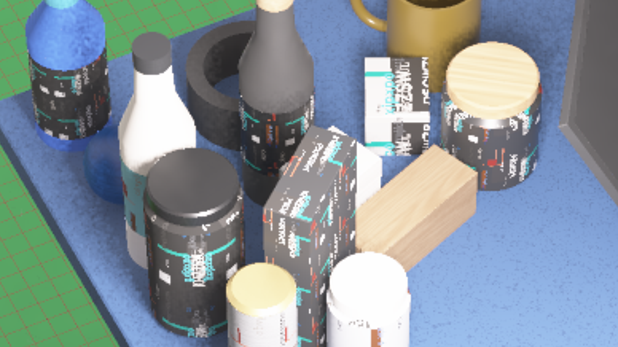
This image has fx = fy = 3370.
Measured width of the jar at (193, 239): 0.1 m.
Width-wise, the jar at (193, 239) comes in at 0.1 m.
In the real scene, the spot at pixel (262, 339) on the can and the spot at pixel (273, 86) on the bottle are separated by 0.3 m, point to point.
